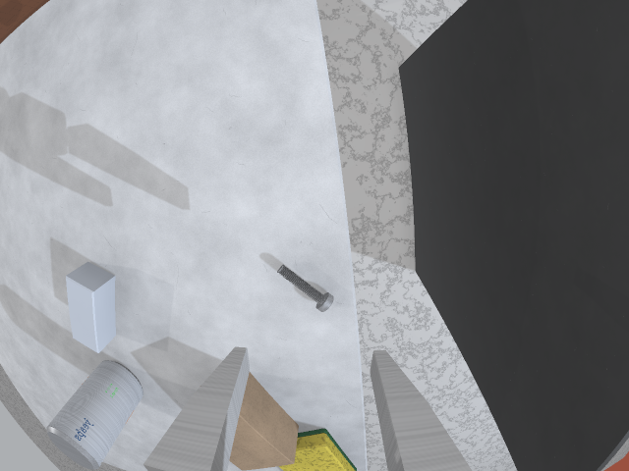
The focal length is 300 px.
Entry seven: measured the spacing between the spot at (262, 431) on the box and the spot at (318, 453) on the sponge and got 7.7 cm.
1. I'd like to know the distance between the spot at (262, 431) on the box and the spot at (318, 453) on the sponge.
7.7 cm
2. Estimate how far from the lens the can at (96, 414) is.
roughly 18 cm
